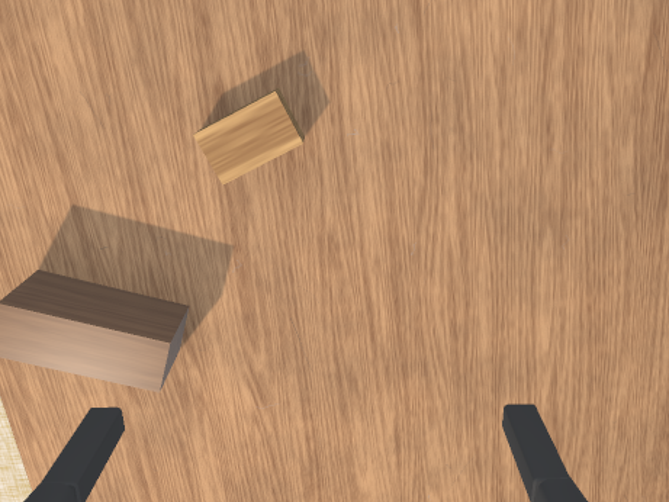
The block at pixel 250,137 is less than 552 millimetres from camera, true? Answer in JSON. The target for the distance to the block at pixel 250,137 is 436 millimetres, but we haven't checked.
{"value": true}
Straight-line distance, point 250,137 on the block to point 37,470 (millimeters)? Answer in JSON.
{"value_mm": 352}
